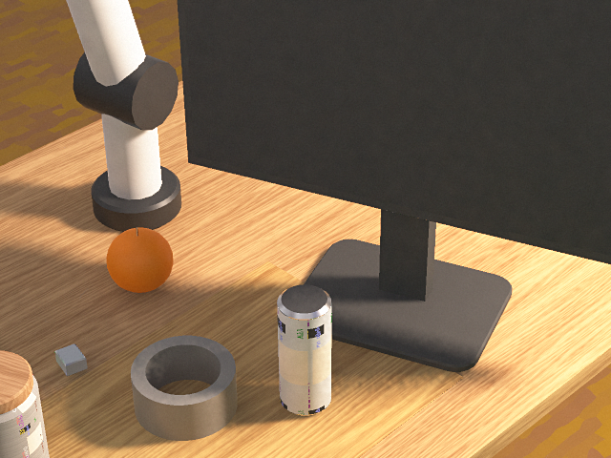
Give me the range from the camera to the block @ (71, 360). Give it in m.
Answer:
1.51 m
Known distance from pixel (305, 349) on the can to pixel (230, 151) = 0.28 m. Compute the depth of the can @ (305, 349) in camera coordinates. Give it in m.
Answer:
1.42 m
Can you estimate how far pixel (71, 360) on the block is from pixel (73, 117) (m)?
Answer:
2.11 m
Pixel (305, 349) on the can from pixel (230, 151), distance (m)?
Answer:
0.28 m
